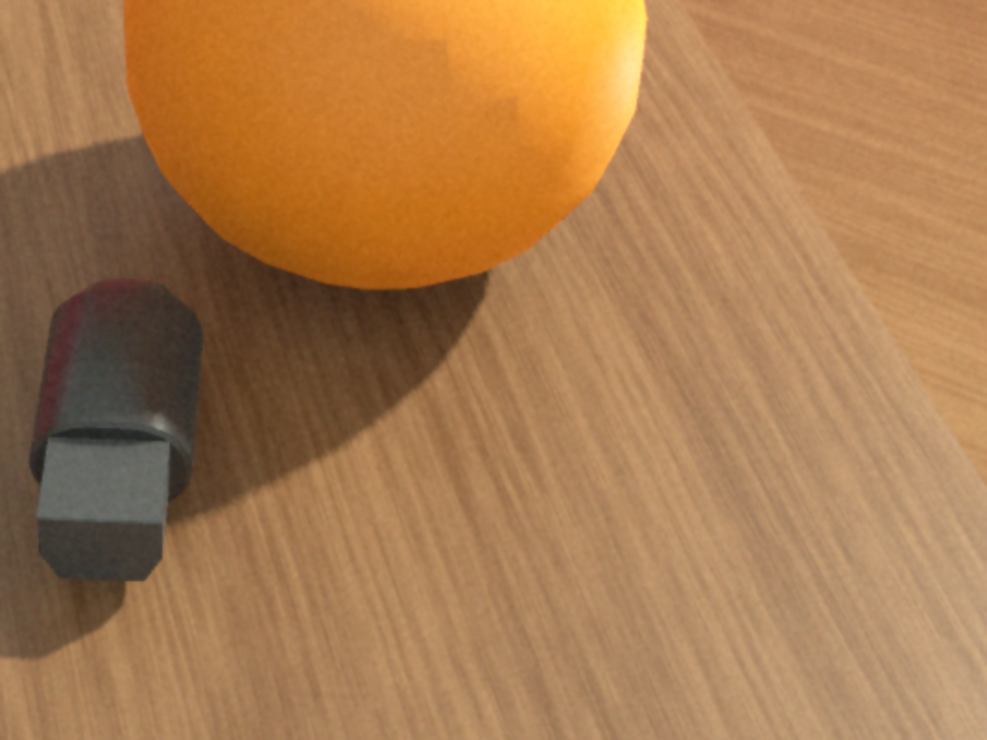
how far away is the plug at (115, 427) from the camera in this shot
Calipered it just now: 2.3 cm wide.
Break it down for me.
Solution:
True span = 2.3 cm (given)
Edges: (36, 423), (194, 436)
Span in the image = sqrt((194 - 36)**2 + (436 - 423)**2) = 159 px
Focal length ~ 2350 px
Distance = focal length * true span / span in the image = 2350 * 2.3 / 159 = 34.0 cm
